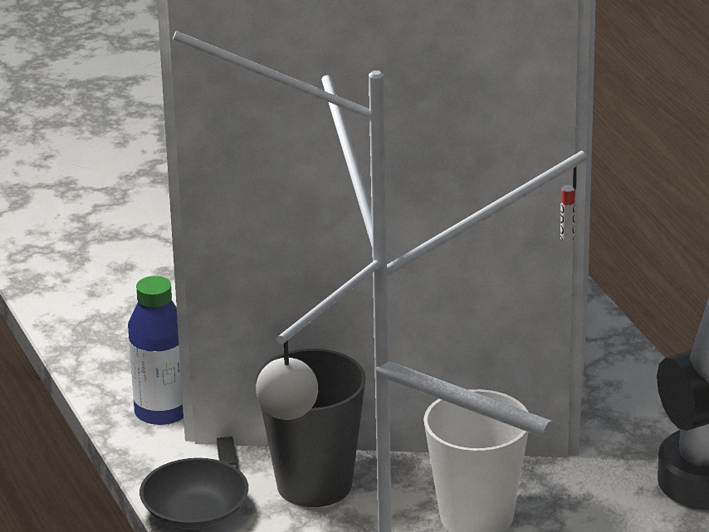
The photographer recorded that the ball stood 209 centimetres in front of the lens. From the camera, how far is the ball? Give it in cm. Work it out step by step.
Distance from the camera = 209.0 cm (from the question)
No estimate is needed, so the answer is 209.0 cm.
